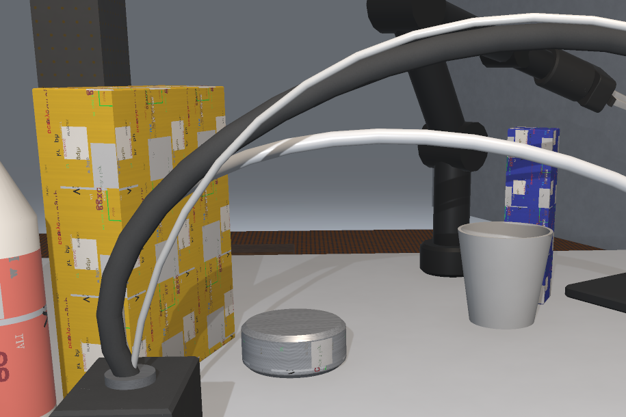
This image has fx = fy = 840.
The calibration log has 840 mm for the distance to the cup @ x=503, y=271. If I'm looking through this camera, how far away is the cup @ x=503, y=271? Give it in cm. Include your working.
Depth = 84.0 cm, as given
Answer: 84.0 cm
